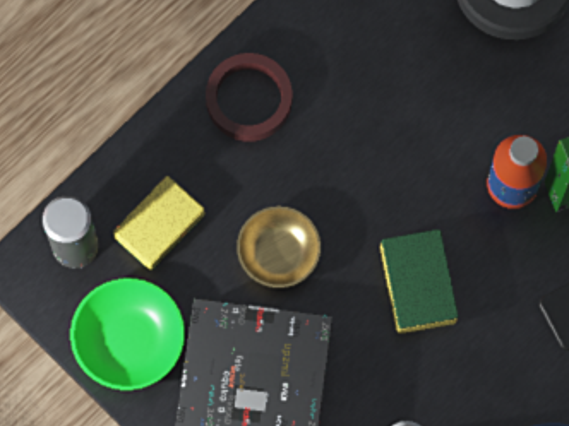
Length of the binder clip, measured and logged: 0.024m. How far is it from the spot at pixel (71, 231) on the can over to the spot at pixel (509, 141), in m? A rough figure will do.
0.5
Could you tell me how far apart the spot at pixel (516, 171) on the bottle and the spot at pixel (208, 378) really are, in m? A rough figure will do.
0.4
